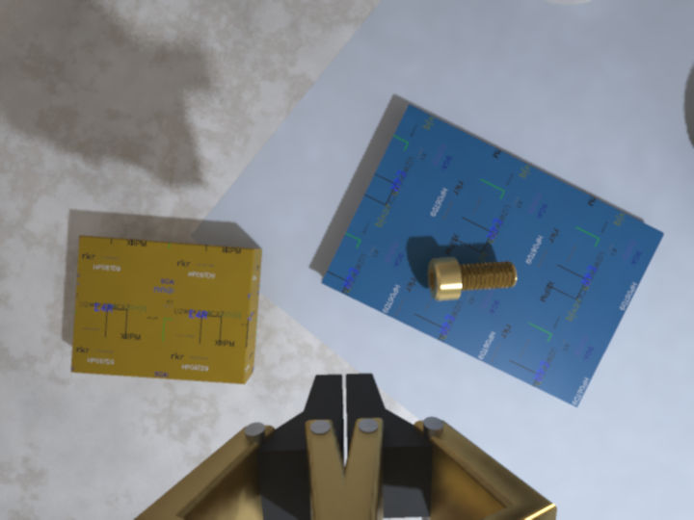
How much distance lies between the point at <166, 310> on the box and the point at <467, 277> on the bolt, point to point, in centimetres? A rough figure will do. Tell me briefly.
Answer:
I get 17 centimeters.
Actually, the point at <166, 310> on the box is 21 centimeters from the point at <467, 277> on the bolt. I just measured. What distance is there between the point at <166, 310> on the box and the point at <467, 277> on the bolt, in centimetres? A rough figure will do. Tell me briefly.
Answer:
The stated value is 21 centimeters.
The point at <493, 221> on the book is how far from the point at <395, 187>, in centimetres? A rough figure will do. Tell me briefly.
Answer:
It comes to 8 centimeters.
